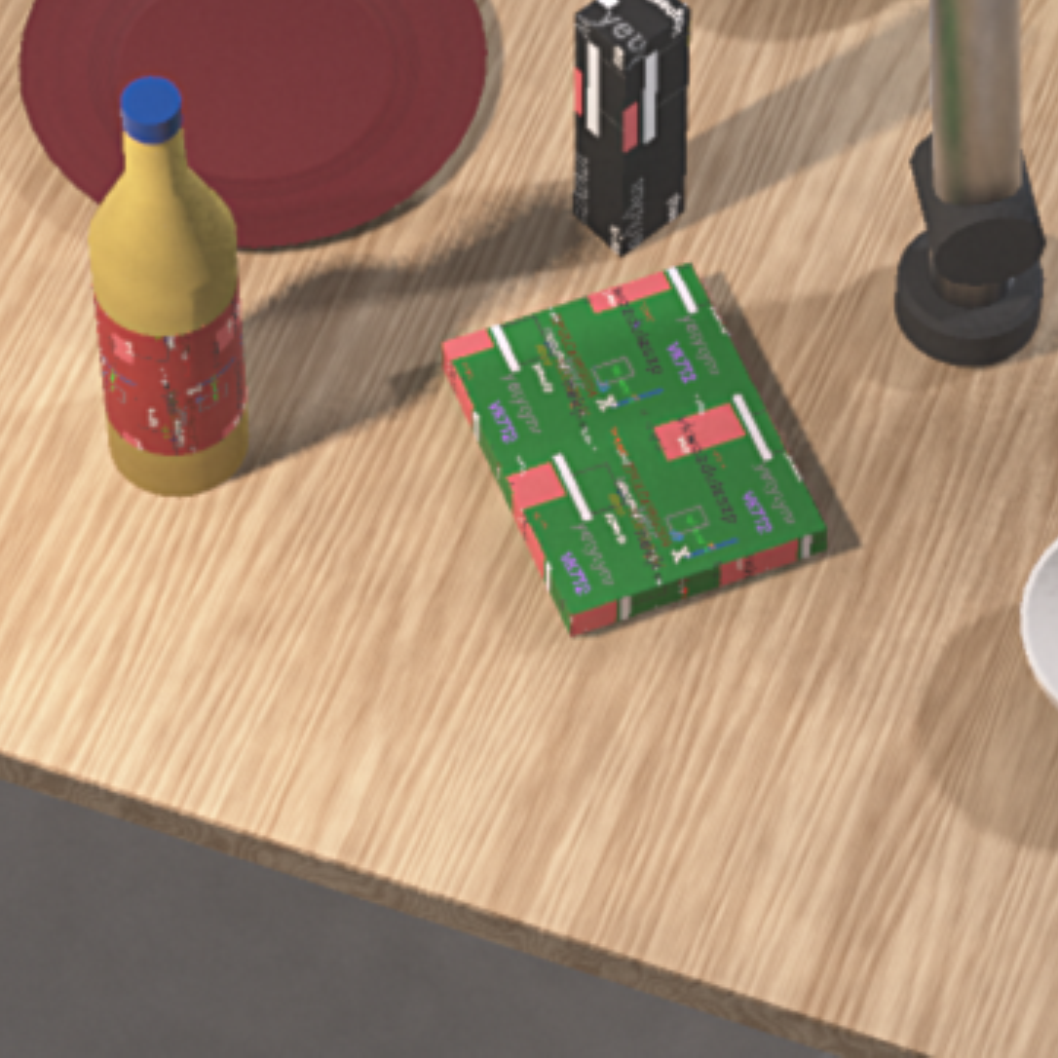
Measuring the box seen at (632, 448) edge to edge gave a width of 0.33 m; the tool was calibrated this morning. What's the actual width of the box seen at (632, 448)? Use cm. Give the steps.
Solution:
Actual span ~ 33.0 cm (given)
No estimate is needed, so the answer is 33.0 cm.
